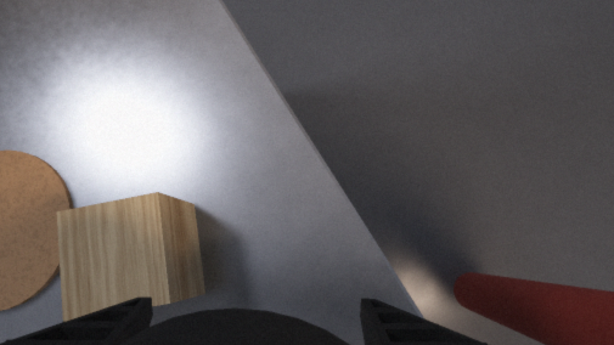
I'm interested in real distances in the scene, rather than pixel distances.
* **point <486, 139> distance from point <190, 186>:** 1.08 m
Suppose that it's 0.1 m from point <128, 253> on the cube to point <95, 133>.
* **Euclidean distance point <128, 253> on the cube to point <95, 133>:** 0.1 m
